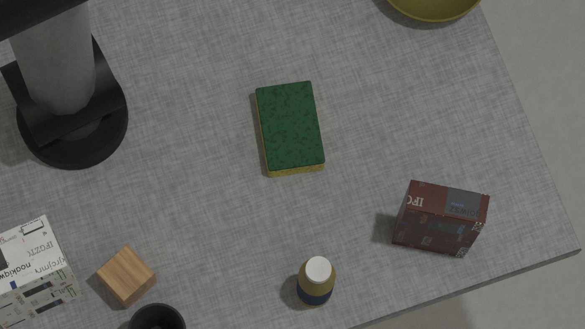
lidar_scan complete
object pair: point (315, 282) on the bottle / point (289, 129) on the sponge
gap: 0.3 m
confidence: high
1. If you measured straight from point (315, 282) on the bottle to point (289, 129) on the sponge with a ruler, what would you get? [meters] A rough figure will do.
The stated value is 0.3 m.
